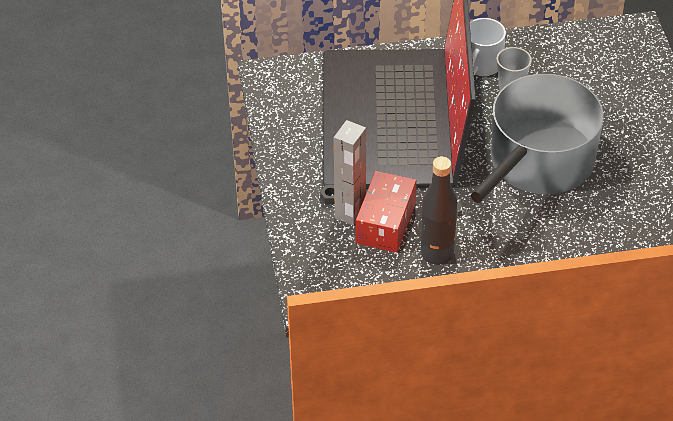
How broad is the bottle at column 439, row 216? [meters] 0.06
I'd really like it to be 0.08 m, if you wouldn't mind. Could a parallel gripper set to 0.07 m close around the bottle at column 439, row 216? Yes
